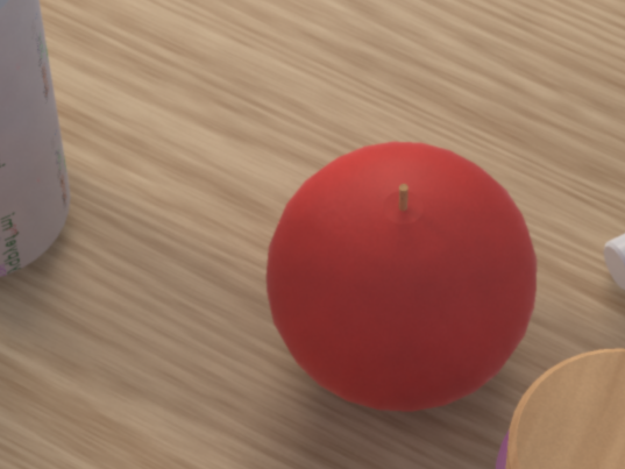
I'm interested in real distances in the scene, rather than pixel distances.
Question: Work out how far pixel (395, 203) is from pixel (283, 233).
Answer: 1.5 inches.

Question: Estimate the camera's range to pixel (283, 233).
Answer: 30.4 inches.

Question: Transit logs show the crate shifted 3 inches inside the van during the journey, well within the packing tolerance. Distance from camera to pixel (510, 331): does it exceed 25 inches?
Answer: Yep.

